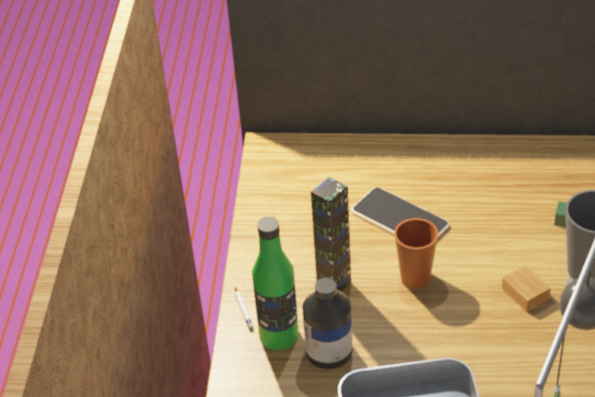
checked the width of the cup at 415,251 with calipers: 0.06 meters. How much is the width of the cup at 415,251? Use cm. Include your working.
Real size ≈ 6.0 cm (your figure)
There's nothing to calculate: the width is 6.0 cm.
